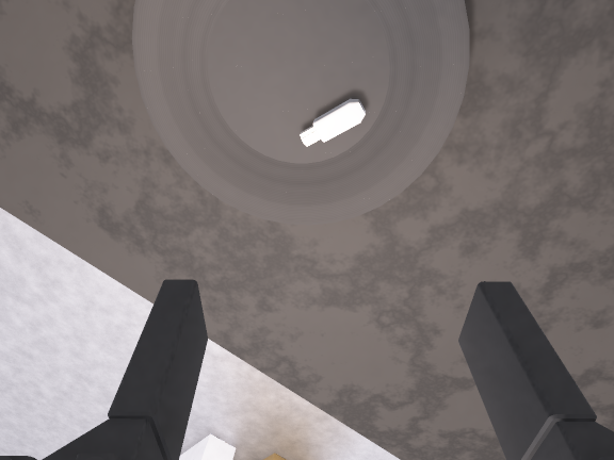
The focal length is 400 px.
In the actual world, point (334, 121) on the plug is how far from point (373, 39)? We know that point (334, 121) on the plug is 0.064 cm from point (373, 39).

Roughly 0.064 meters. The 0.064 cm figure must have the wrong number or unit.

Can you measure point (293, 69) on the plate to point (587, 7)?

0.204 meters

